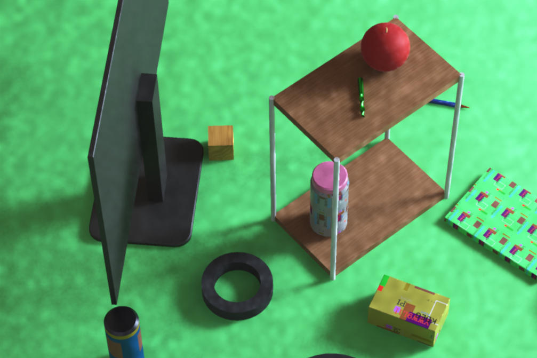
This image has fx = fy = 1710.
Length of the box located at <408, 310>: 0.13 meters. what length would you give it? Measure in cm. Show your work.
True span ≈ 13.0 cm (from the question)
No estimate is needed, so the answer is 13.0 cm.
